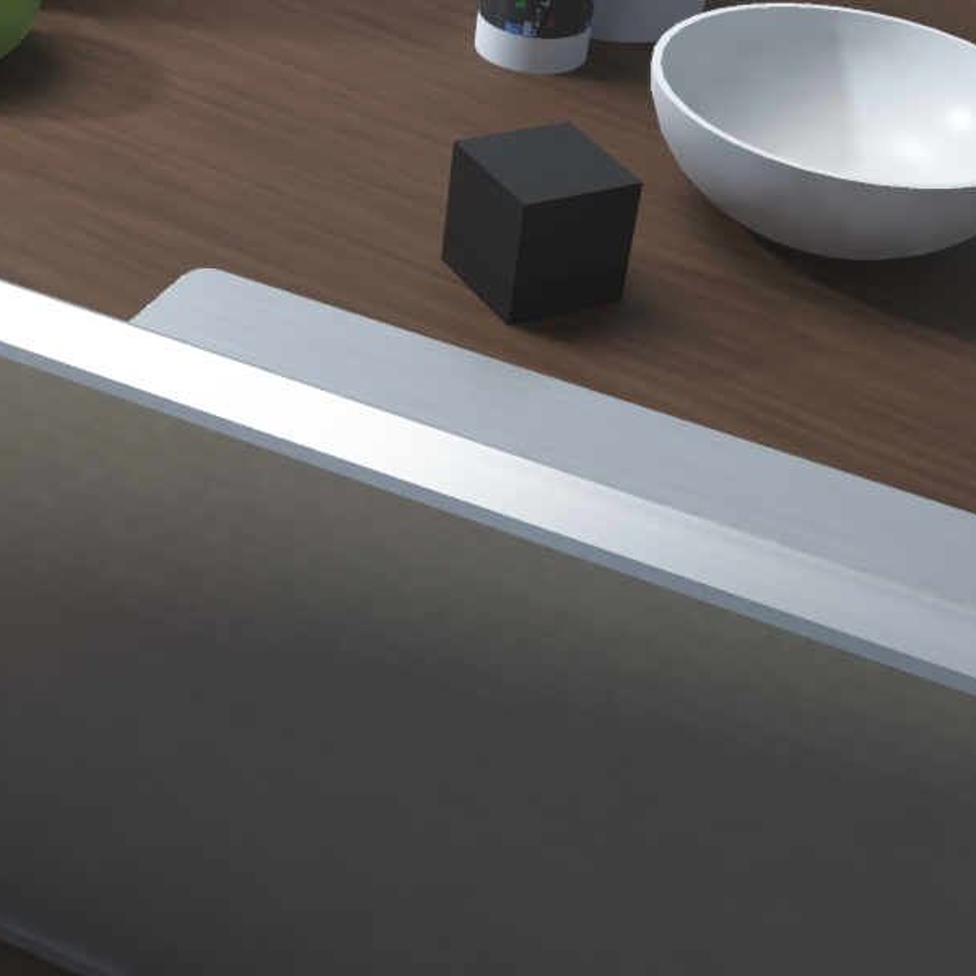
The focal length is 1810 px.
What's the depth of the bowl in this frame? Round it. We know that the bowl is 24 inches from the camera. 24 inches
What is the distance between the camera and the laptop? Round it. 6 inches
